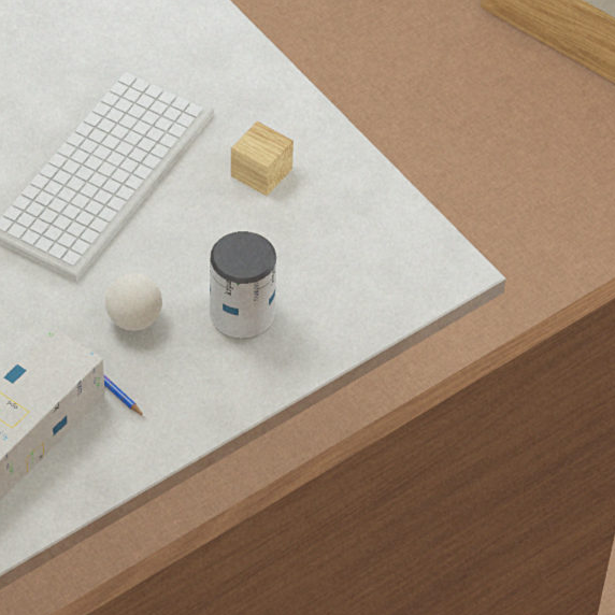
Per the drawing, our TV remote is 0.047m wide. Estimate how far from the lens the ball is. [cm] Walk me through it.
Physical size ≈ 6.3 cm
Edge pixels: (105, 302), (161, 302)
Size in the image = 161 - 105 = 56 px
Focal length ≈ 2780 px
Distance = focal length * physical size / size in the image = 2780 * 6.3 / 56 = 312.8 cm
